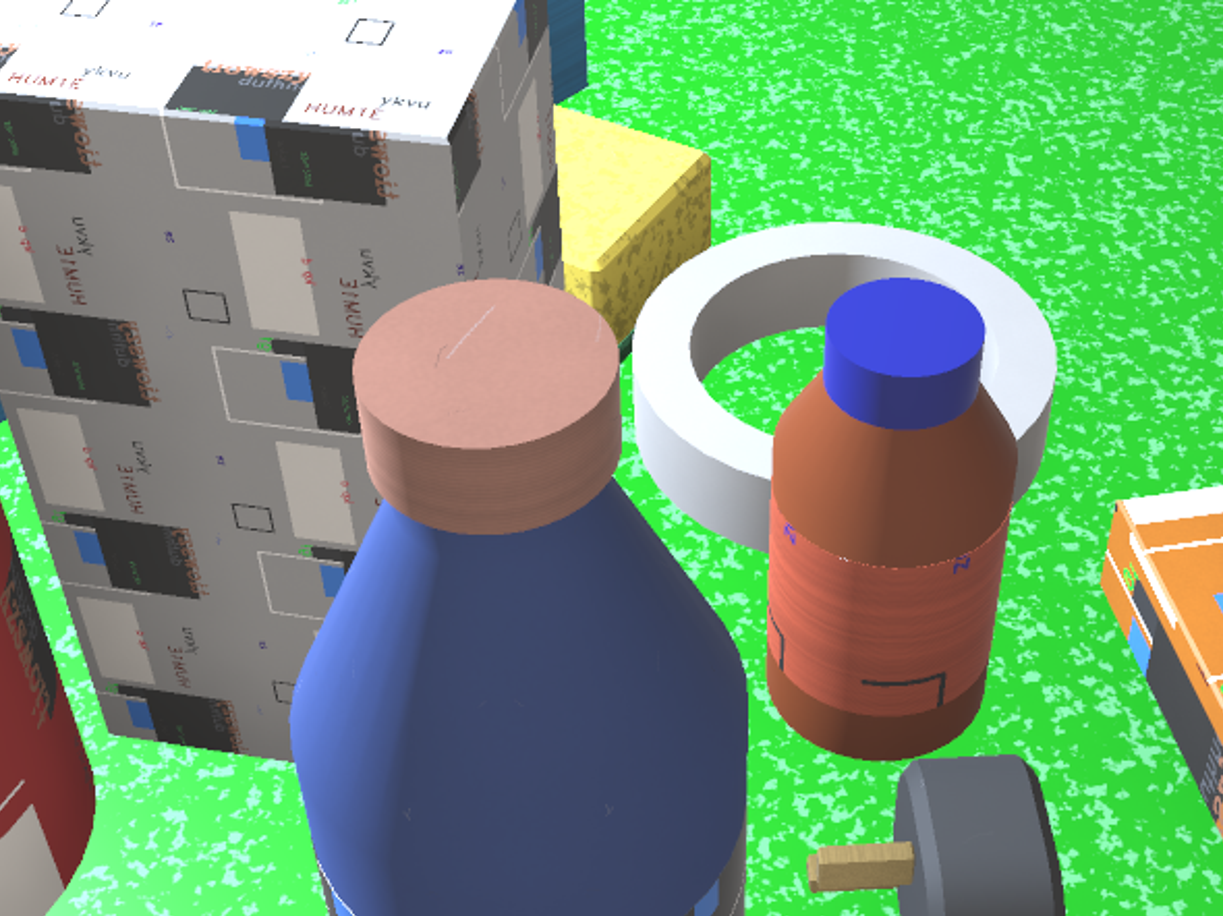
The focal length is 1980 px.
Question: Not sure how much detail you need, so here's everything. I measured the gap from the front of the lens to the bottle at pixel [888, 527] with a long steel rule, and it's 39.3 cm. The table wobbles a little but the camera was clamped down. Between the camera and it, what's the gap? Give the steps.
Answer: Depth: about 39.3 cm, as given
No estimate is needed, so the answer is 39.3 cm.
